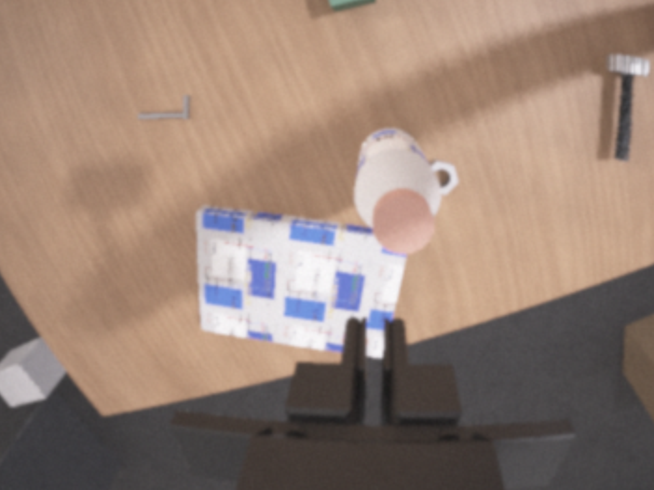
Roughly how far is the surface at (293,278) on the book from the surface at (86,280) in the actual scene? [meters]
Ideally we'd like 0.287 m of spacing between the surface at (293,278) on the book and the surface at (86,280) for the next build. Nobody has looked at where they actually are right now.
0.256
